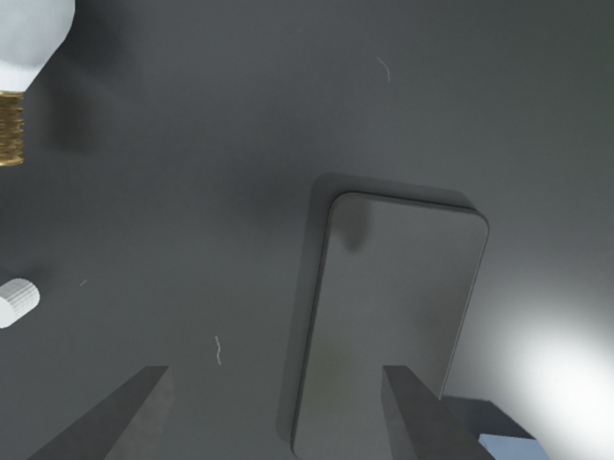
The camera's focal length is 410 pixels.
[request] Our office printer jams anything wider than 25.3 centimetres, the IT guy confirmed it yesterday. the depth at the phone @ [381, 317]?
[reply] 18.8 centimetres
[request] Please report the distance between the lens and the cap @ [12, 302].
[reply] 18 centimetres
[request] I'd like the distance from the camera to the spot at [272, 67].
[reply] 16.5 centimetres
